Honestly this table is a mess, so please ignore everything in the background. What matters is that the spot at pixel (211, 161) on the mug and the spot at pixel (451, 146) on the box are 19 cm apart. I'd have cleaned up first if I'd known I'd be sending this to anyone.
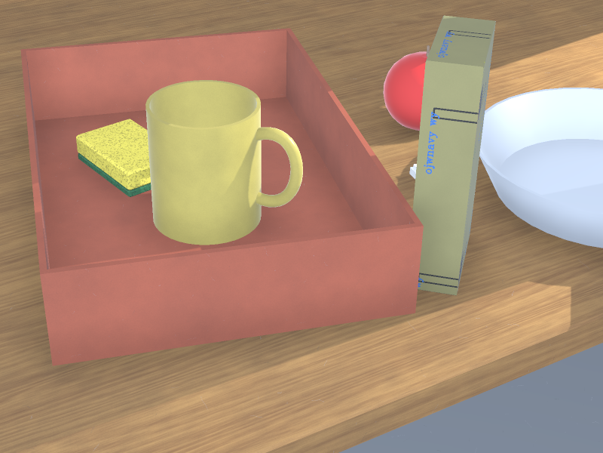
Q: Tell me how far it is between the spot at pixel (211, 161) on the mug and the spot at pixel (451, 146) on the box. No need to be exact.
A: 19 cm
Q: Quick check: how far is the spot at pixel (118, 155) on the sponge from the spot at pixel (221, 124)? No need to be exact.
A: approx. 10 cm
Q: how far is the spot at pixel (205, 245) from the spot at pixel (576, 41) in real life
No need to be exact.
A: approx. 61 cm
